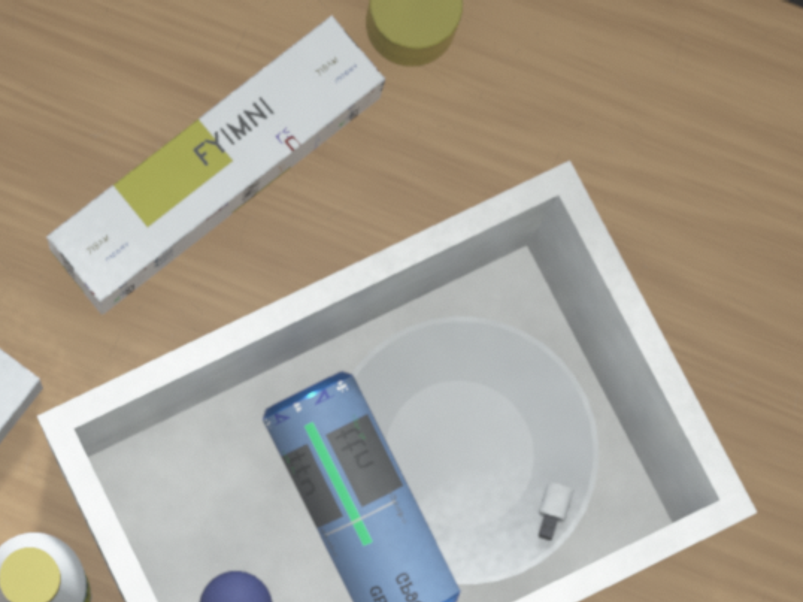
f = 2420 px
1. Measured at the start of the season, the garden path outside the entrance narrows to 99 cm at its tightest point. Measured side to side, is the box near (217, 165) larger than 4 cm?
yes
